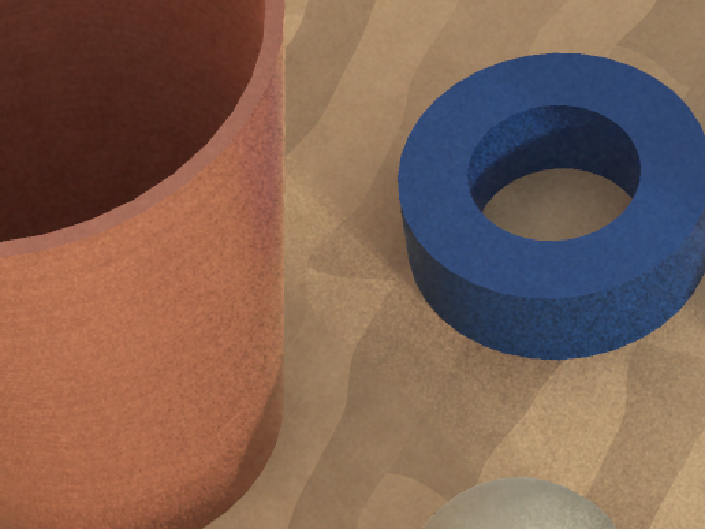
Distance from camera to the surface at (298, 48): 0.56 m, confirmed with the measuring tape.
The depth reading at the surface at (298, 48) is 0.56 m.
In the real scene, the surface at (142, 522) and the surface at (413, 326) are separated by 0.062 m, point to point.
